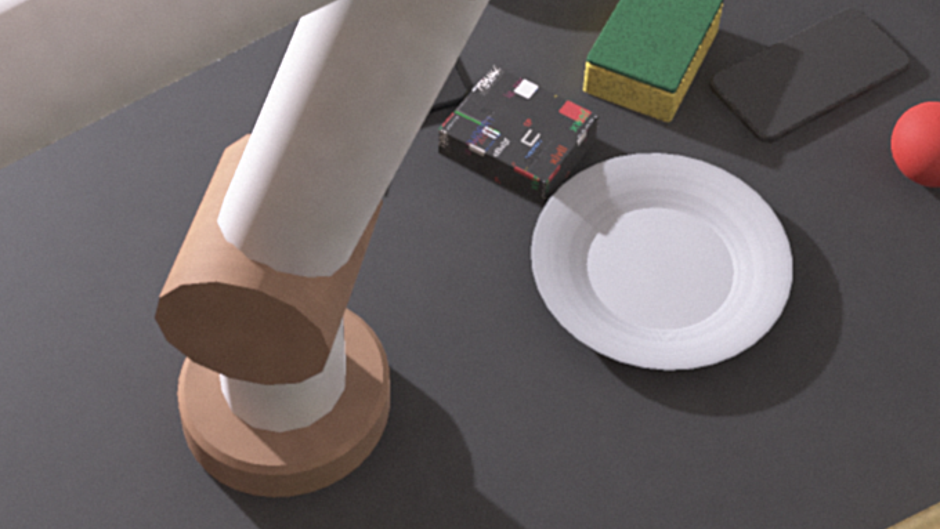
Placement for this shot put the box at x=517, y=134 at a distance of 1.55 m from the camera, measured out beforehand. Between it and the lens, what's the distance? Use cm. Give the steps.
Depth = 155.0 cm (your figure)
No estimate is needed, so the answer is 155.0 cm.
